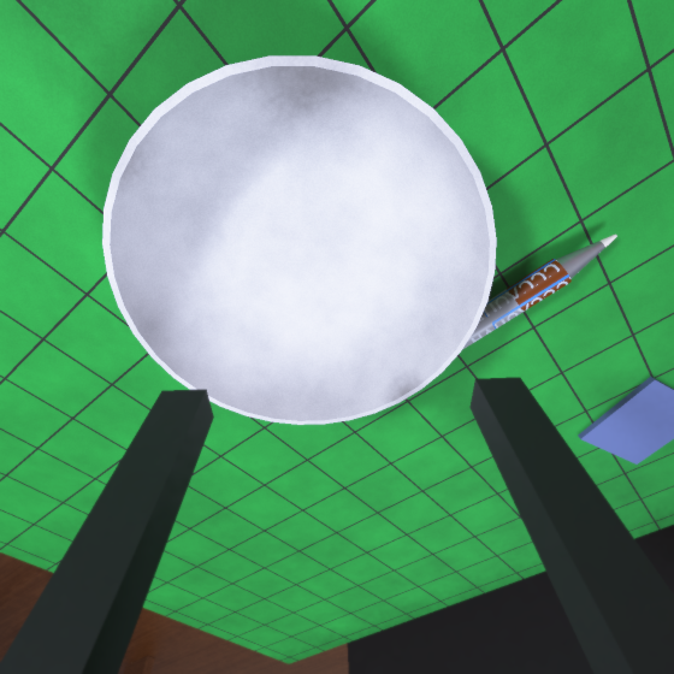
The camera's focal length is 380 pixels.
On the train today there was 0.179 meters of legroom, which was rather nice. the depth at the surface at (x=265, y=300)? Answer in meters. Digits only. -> 0.232
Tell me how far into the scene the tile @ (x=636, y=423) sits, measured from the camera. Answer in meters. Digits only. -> 0.3
